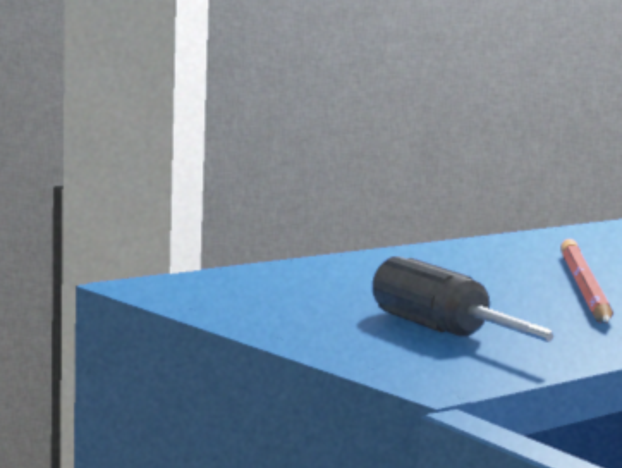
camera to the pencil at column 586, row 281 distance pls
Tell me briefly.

63.8 centimetres, roughly.

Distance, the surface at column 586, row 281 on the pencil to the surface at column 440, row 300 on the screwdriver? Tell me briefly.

~10.2 centimetres

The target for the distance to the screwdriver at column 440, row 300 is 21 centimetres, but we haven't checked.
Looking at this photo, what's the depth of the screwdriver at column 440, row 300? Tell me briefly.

I'd say 56 centimetres.

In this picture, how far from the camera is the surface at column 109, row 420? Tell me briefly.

That's 61.3 centimetres.

